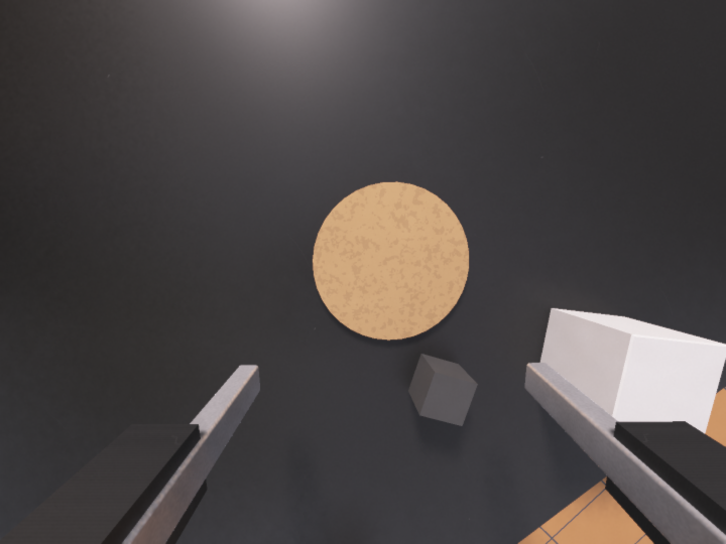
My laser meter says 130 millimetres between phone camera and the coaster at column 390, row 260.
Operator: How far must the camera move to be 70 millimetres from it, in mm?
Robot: 60 millimetres
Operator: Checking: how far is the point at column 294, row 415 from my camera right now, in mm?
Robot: 138 millimetres
